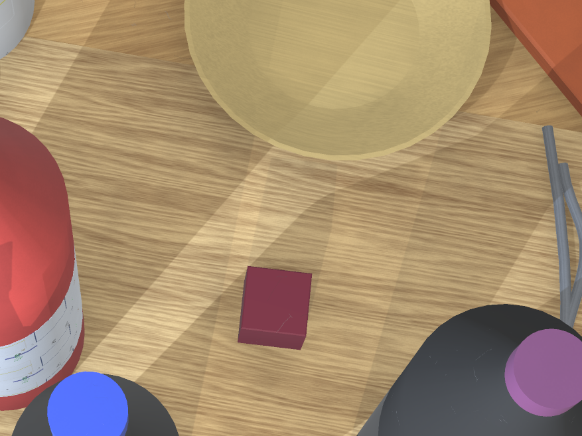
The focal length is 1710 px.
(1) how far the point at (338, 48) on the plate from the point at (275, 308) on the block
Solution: 0.172 meters
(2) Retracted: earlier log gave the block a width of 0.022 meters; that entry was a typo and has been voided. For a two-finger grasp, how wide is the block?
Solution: 0.036 meters
